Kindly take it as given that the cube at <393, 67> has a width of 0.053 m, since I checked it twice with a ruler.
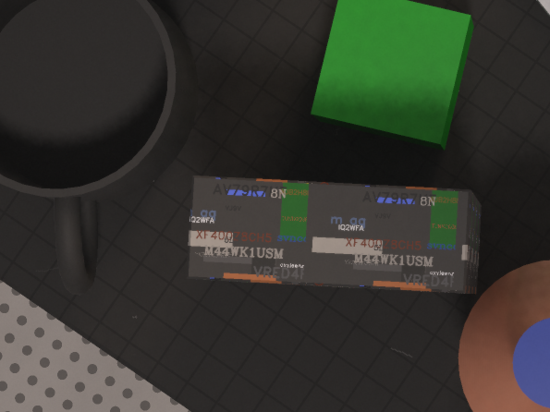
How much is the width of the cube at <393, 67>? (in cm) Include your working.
Physical size = 5.3 cm, as given
There's nothing to calculate: the width is 5.3 cm.
